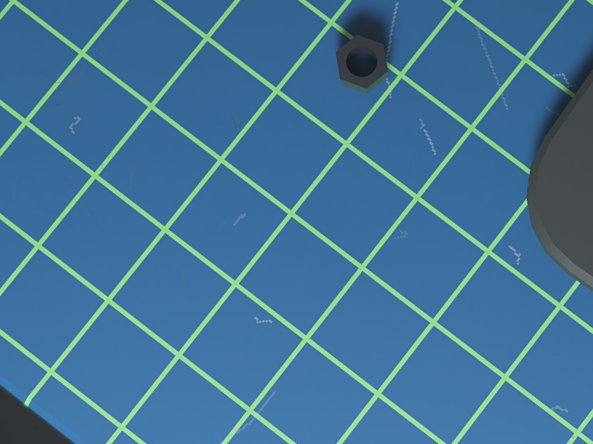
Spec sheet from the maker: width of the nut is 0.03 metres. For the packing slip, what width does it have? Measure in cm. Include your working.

True size ≈ 3.0 cm (given)
So the width is 3.0 cm.
